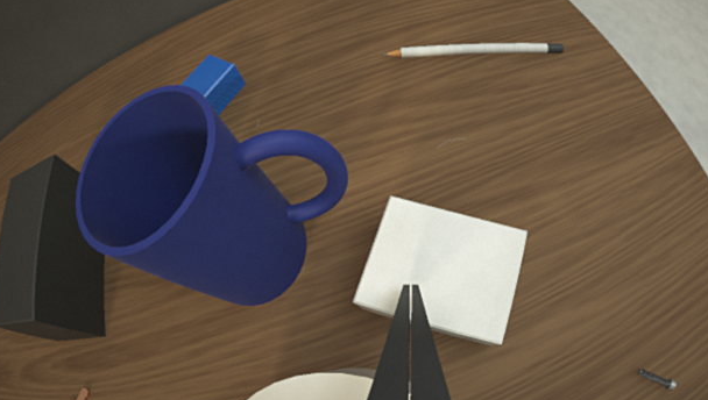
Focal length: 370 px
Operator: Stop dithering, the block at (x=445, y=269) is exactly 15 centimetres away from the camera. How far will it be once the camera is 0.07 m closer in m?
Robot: That comes to 0.08 m.
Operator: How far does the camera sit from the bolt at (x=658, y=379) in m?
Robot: Depth: 0.126 m.
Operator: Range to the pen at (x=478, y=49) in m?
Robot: Depth: 0.222 m.
